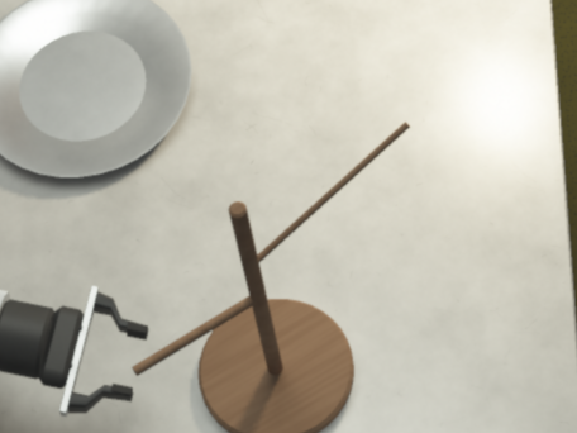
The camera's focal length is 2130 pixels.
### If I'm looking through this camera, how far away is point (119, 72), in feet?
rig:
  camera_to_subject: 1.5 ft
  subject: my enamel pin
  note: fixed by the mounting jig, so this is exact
7

